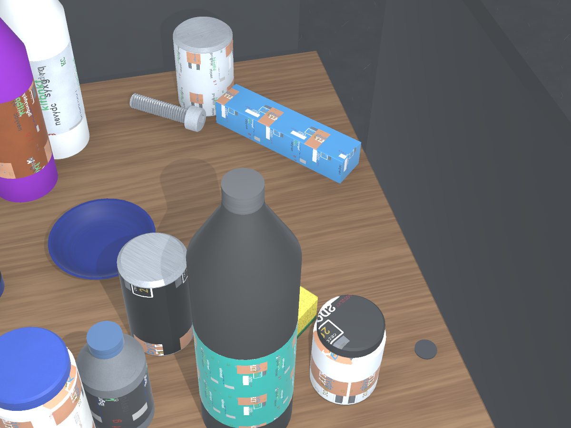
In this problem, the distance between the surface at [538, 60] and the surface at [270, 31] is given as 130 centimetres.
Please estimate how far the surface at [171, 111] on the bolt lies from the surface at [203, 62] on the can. Roughly 9.3 centimetres.
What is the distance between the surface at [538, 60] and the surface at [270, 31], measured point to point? 130 centimetres.
